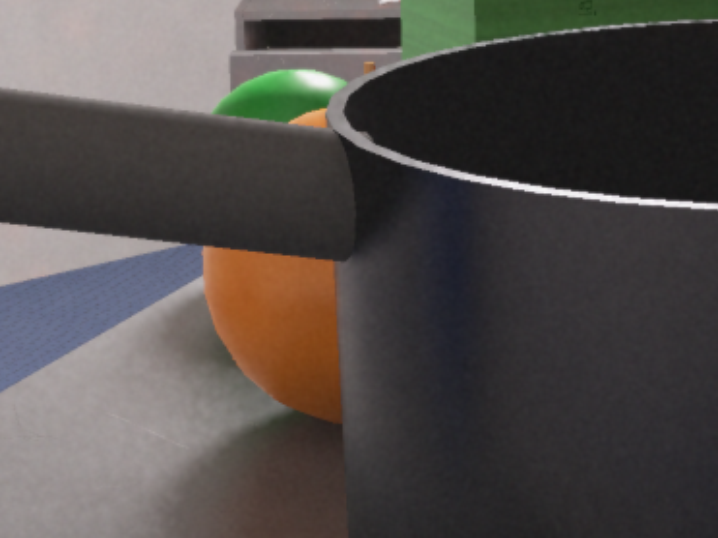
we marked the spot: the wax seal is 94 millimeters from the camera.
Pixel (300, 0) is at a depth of 1973 millimeters.
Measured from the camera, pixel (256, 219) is 444 millimeters away.
